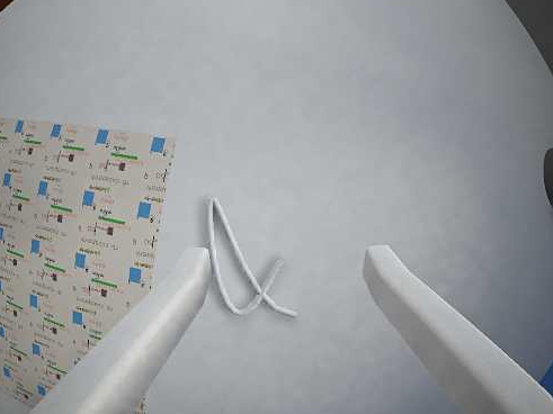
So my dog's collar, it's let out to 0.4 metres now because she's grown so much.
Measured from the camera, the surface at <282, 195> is 0.21 metres away.
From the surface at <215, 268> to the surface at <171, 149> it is 0.09 metres.
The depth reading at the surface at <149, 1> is 0.2 metres.
